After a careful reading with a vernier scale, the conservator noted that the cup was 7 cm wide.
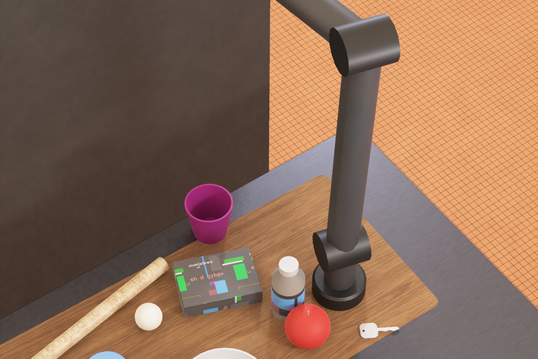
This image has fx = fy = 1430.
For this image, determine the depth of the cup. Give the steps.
Actual size = 7.0 cm, as given
Edges: (189, 220), (232, 205)
Size in pixels = √((232 − 189)² + (220 − 205)²) = 46 px
Depth = focal length × actual size / size in pixels = 1430 × 7.0 / 46 = 217.6 cm
